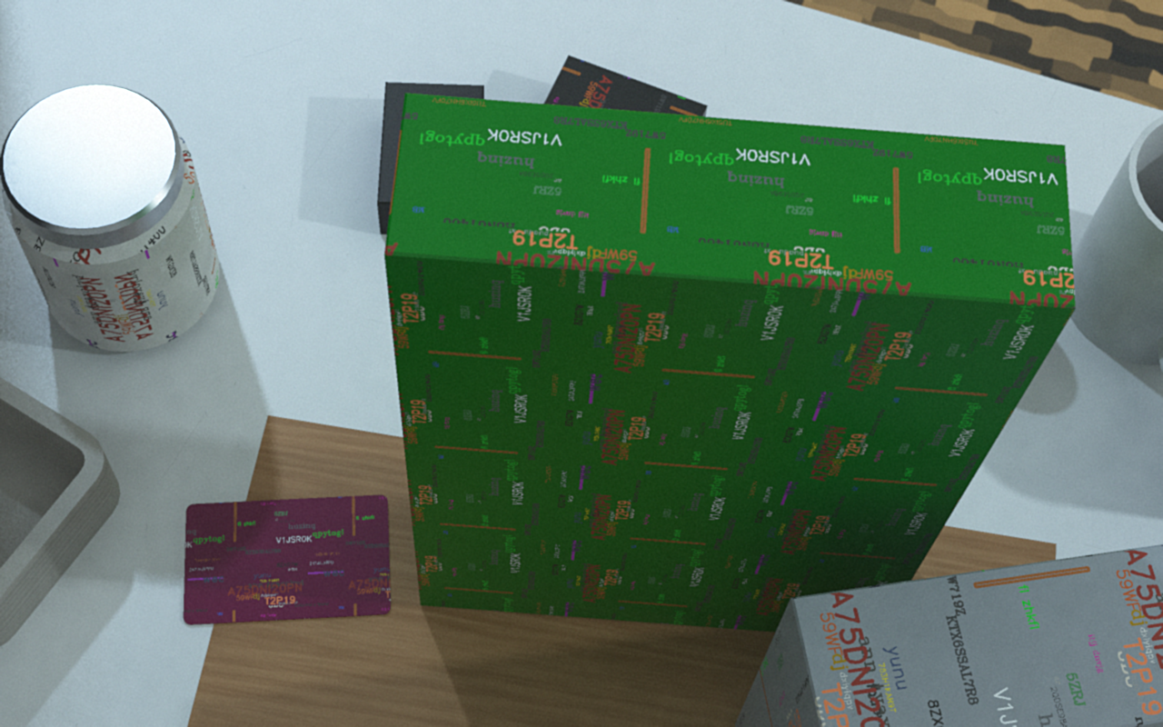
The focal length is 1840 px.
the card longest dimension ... 86 millimetres
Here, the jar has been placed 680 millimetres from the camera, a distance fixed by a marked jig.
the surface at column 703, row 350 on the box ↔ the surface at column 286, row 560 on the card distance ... 275 millimetres
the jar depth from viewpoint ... 680 millimetres
